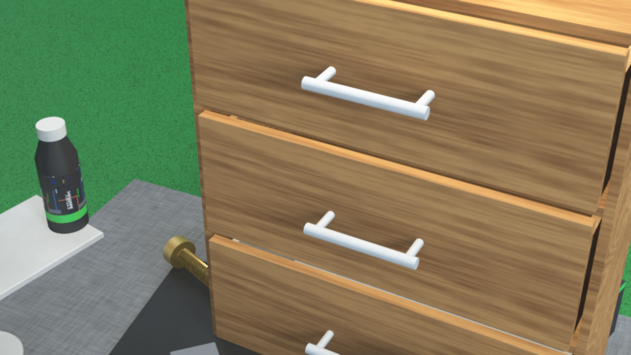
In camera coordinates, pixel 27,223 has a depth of 1.05 m.
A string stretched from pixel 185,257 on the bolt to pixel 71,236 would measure 0.17 m.
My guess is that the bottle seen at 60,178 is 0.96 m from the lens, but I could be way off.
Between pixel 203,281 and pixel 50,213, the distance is 0.21 m.
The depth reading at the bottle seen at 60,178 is 0.99 m.
